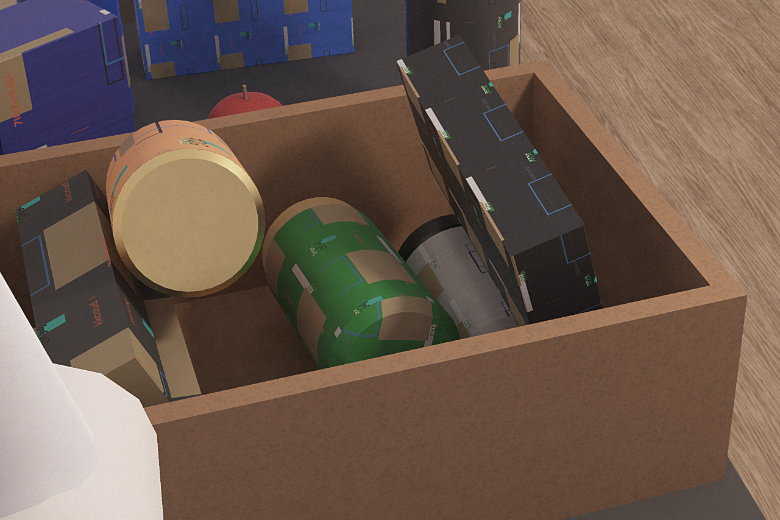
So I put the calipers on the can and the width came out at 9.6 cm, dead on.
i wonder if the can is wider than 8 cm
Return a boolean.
True

